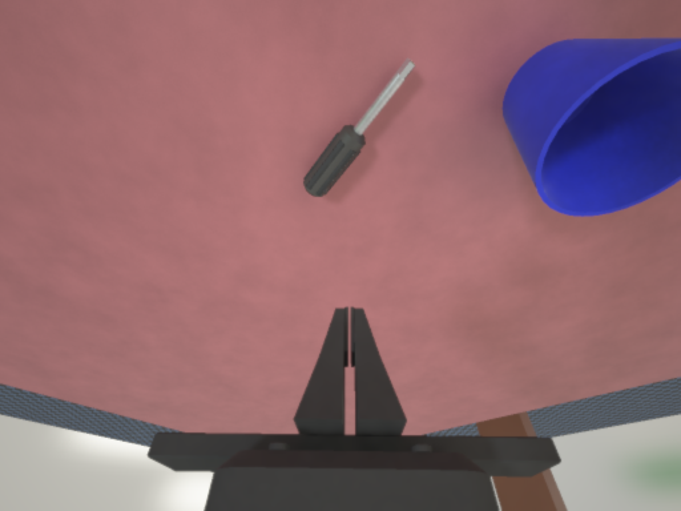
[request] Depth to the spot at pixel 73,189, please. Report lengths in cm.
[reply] 27.4 cm
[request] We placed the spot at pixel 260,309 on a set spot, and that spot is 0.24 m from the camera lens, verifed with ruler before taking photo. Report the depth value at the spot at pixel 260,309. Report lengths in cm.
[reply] 24 cm
